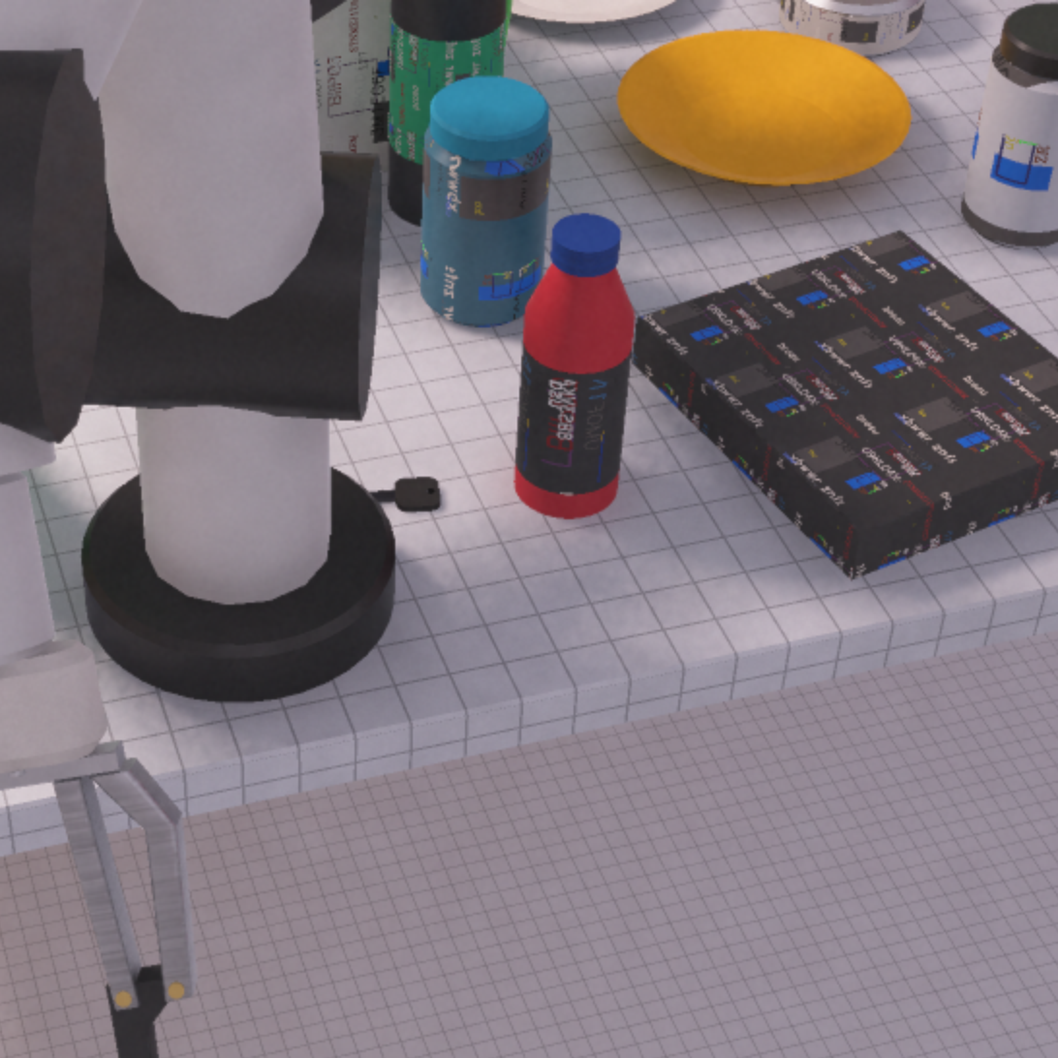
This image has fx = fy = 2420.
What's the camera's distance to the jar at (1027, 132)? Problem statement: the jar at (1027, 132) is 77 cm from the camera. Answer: 77 cm
